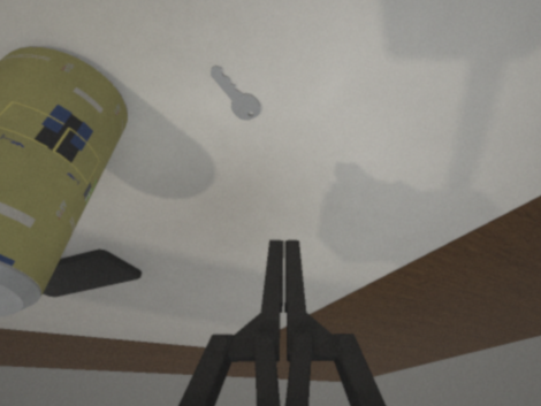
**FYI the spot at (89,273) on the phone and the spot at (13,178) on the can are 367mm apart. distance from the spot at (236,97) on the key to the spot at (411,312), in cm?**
361.1 centimeters

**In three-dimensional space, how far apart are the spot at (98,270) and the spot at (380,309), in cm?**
319.3 centimeters

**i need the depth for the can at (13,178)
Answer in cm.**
15.8 centimeters

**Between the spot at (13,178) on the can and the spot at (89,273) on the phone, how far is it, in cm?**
36.7 centimeters

